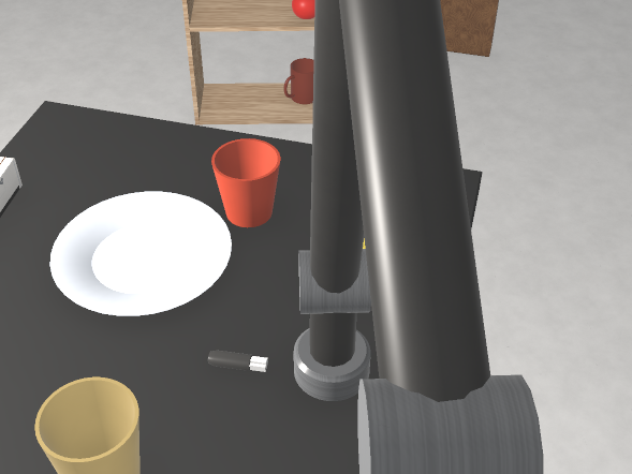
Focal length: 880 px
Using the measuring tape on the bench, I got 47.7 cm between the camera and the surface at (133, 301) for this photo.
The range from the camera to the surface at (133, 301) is 47.7 cm.
